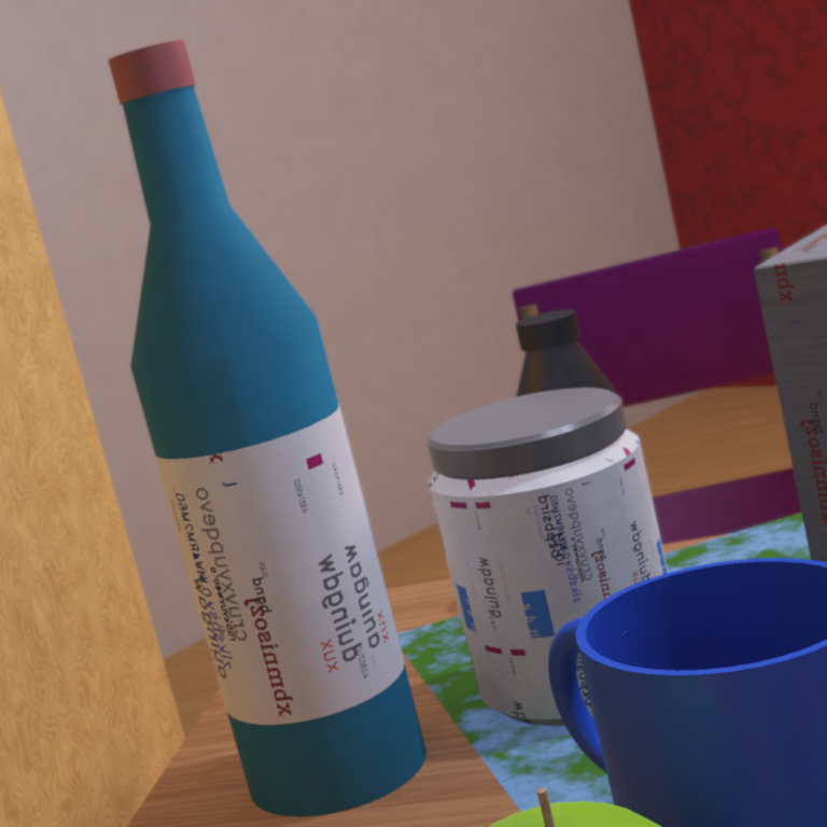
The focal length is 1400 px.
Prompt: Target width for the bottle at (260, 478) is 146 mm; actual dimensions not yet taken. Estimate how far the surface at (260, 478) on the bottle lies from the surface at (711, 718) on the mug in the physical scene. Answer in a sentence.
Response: I'd say 195 mm.

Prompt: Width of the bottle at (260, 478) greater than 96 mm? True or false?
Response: false

